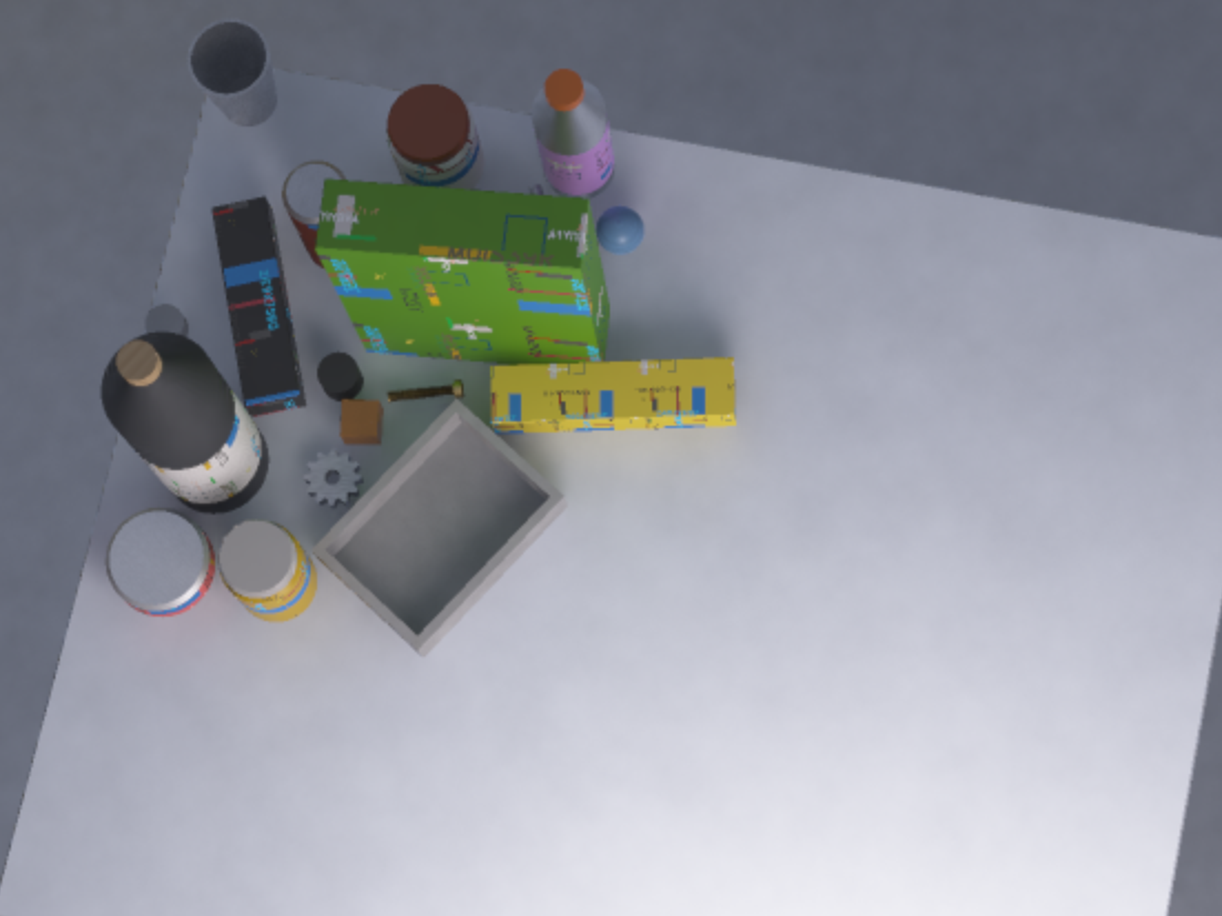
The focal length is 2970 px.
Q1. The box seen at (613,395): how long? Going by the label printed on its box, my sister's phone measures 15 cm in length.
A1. 19 cm

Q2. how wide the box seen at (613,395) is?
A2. 5 cm

